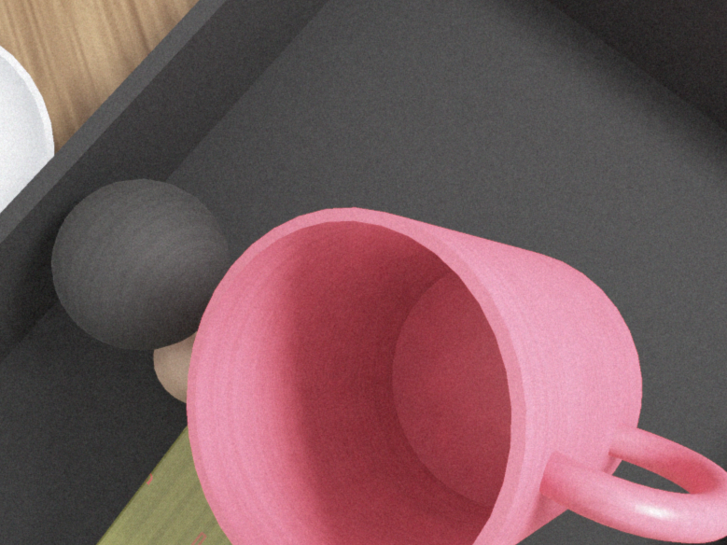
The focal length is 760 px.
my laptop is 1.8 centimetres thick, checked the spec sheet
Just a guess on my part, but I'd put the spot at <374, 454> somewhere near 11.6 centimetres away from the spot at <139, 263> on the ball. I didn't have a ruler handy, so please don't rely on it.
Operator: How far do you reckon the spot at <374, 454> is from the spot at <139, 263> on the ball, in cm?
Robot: 10 cm
